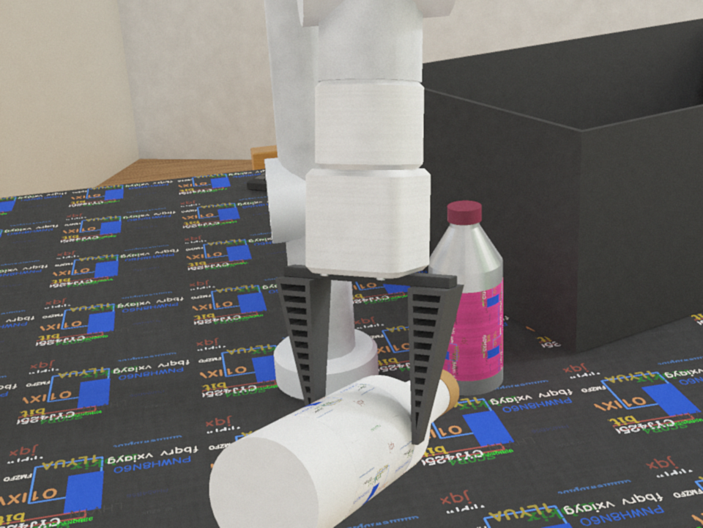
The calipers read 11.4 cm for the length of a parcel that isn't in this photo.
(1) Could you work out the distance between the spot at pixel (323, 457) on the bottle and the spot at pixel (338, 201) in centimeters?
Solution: 14
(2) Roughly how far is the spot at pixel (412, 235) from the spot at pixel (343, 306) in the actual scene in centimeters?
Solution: 36.7
